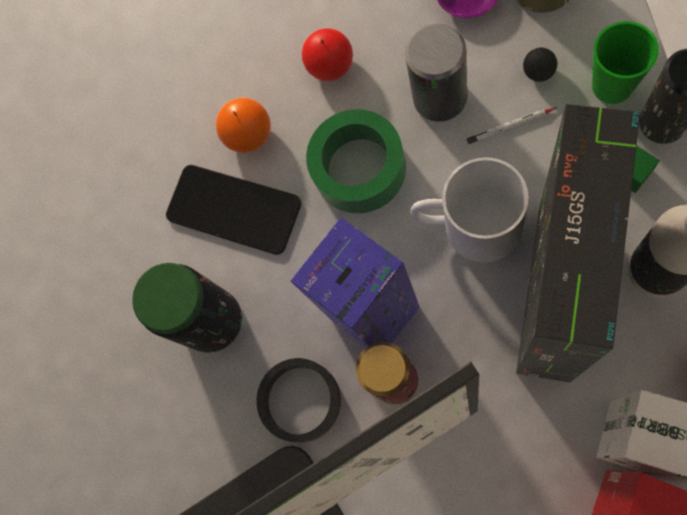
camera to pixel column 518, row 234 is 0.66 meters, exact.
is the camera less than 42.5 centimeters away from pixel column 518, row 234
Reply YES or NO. NO.
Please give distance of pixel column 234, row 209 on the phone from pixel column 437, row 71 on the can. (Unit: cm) 22.4 centimeters.
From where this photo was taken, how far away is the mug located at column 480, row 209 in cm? 70.6 centimeters.
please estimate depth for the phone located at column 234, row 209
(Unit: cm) 73.9 centimeters.
